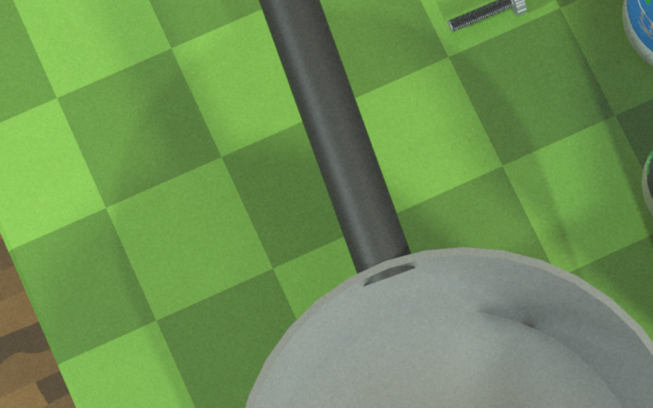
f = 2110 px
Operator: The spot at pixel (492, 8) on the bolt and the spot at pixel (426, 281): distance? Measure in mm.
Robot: Around 142 mm.
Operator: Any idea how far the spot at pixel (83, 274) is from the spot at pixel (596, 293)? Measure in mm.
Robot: Approximately 226 mm.
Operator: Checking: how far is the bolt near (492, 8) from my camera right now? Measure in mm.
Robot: The camera is 899 mm from the bolt near (492, 8).
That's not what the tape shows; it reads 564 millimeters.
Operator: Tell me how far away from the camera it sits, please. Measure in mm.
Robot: It's 564 mm away.
